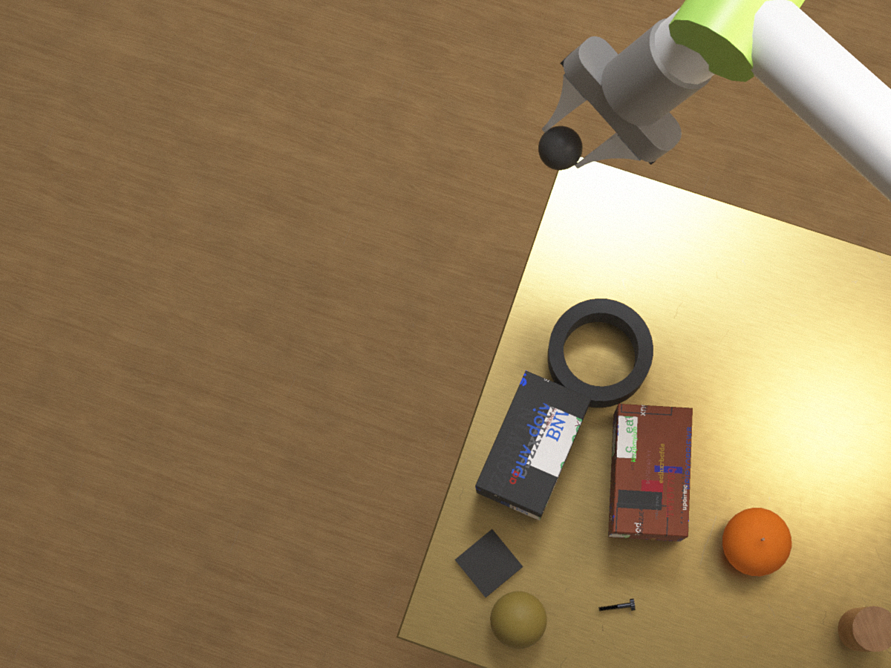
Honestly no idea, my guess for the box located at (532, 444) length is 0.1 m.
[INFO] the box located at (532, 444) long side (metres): 0.13
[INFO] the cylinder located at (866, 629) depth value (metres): 1.54
